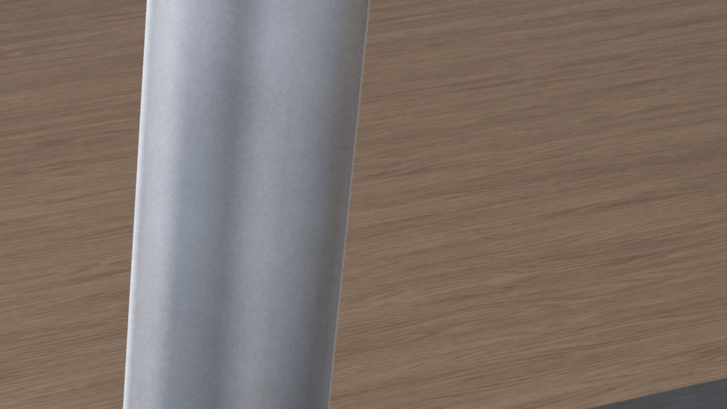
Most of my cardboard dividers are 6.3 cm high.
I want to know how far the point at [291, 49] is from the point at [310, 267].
5.1 cm
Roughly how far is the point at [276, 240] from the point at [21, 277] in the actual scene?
214 cm
